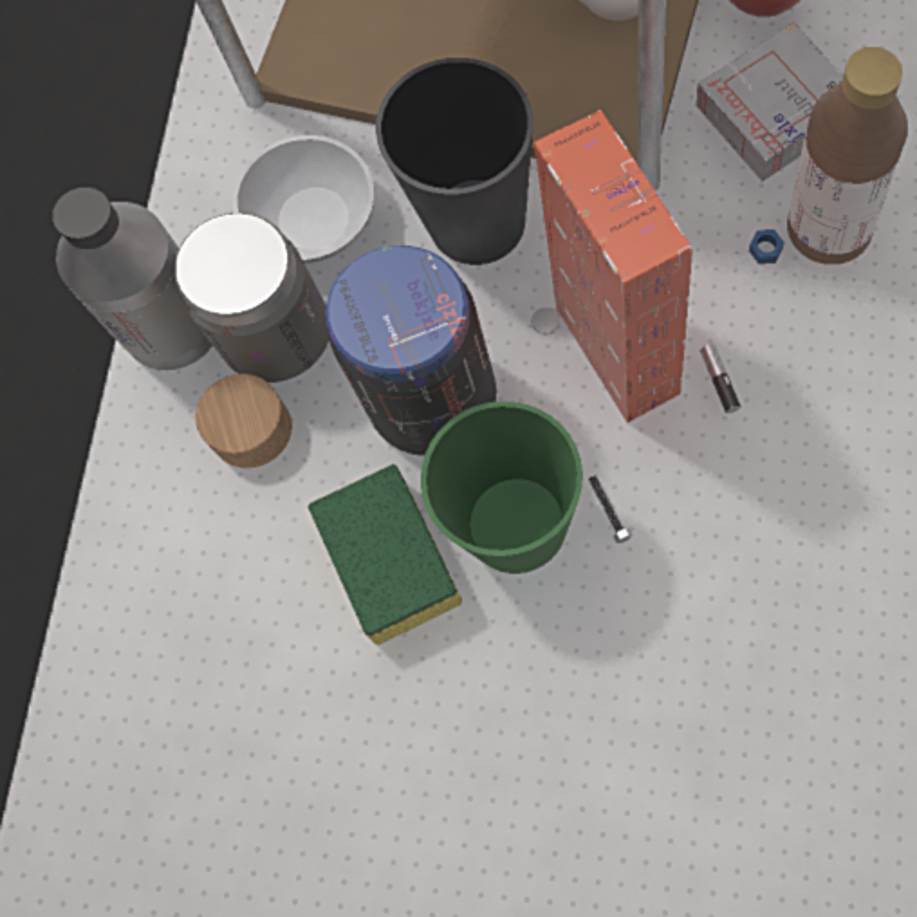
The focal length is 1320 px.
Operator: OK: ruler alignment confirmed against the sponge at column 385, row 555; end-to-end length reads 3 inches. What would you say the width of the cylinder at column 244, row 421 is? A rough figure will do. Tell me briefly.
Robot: 2 inches
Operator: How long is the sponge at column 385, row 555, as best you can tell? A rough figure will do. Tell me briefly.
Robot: The answer is 3 inches.
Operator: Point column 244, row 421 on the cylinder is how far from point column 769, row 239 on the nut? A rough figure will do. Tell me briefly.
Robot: Straight line: 11 inches.
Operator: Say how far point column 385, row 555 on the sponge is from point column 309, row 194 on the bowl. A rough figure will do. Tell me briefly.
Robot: Straight line: 8 inches.
